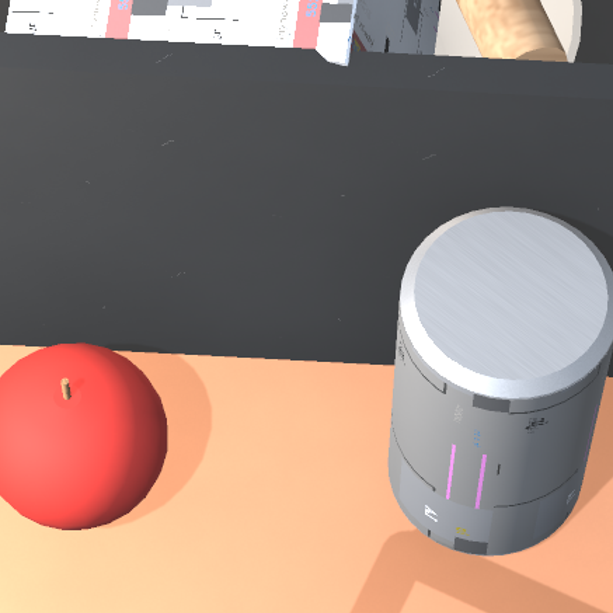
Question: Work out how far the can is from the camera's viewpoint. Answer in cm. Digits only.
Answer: 75.9

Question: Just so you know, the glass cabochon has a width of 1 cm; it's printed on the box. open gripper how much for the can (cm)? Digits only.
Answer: 6.4

